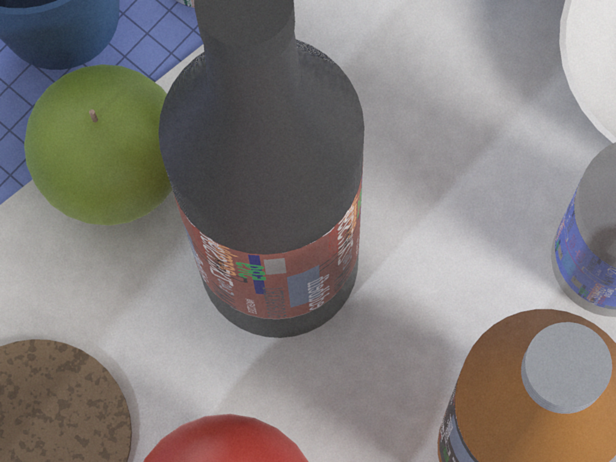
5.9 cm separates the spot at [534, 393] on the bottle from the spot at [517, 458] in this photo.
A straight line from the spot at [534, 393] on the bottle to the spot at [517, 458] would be 5.9 cm long.
